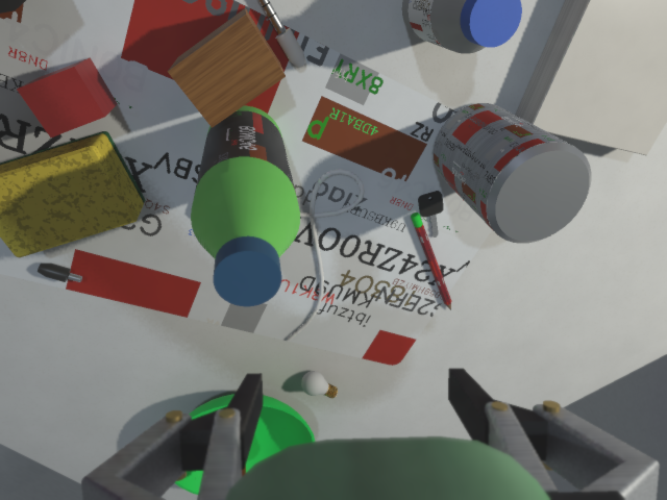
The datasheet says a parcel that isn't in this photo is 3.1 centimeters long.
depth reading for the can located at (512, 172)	28.8 centimeters
